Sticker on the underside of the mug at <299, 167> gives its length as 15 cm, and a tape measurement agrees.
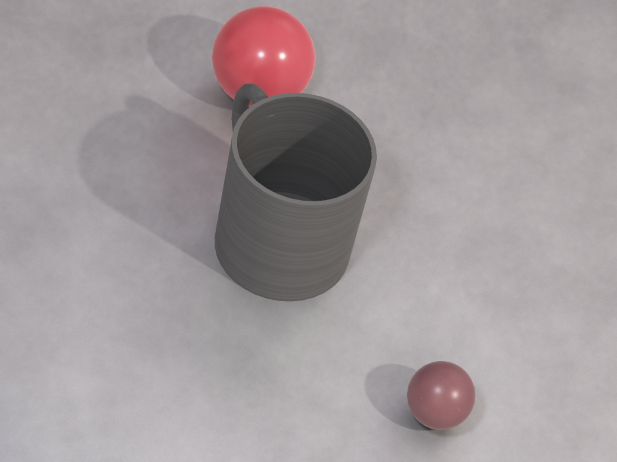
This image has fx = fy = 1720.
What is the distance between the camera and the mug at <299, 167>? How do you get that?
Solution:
True size = 15.0 cm (as stated)
Opposite edges: (273, 299), (311, 95)
Size in the image = √((311 - 273)² + (299 - 95)²) = 208 px
Distance = focal length × true size / size in the image = 1720 × 15.0 / 208 = 124.0 cm
